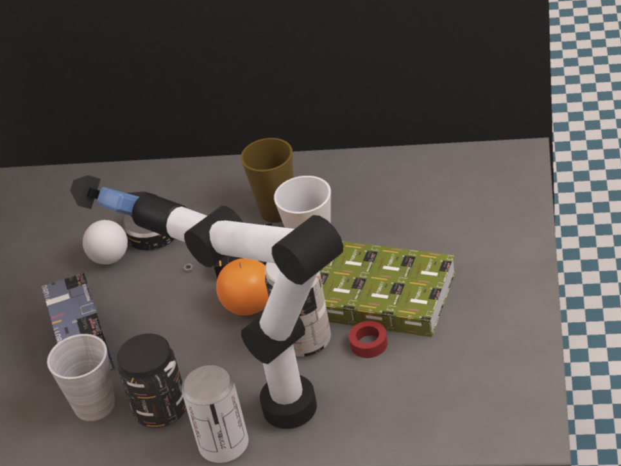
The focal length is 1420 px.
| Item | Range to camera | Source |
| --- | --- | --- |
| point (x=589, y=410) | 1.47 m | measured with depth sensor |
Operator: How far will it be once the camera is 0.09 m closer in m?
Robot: It works out to 1.38 m.
